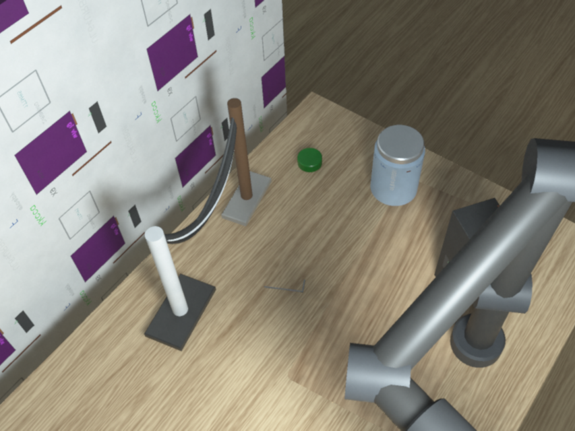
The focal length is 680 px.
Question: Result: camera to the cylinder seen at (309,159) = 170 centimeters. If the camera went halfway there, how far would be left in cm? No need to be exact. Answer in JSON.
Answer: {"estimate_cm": 85}

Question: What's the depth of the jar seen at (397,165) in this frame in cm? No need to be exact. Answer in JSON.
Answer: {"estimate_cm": 152}

